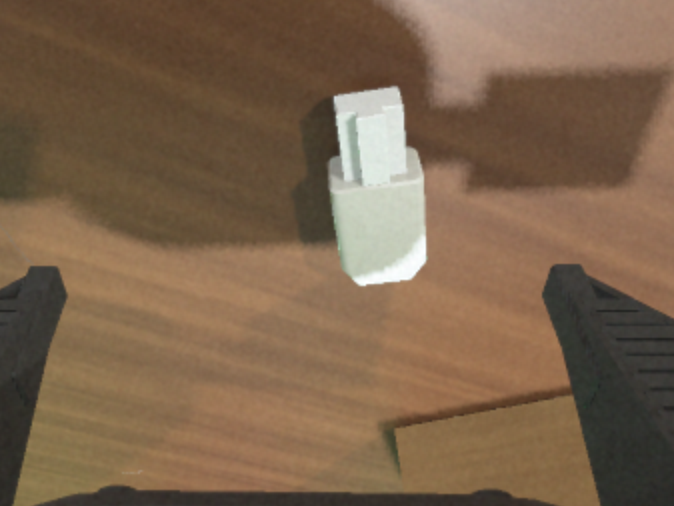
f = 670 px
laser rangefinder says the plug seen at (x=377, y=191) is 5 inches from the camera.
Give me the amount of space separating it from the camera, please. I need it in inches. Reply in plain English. The distance from the camera to the plug seen at (x=377, y=191) is 5 inches.
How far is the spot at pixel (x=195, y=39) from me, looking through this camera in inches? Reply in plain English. Measured from the camera, the spot at pixel (x=195, y=39) is 4.5 inches away.
